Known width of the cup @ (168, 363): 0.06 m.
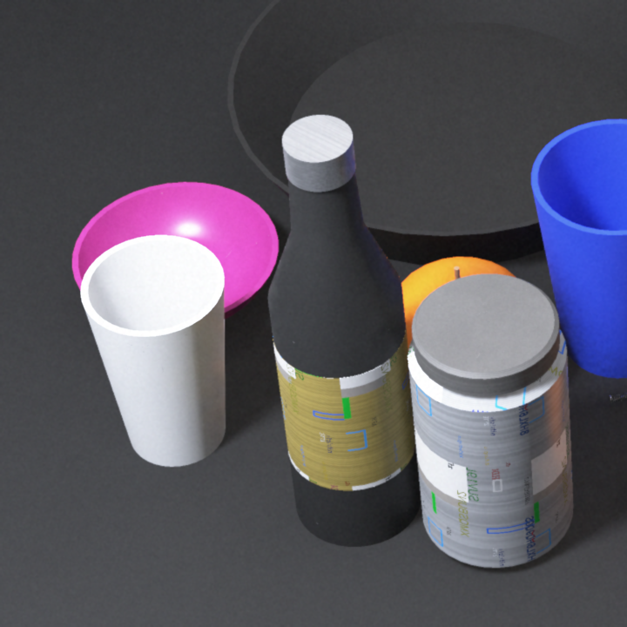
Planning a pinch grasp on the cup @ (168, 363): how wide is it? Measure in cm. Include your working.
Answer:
True size = 6.0 cm (given)
No estimate is needed, so the answer is 6.0 cm.
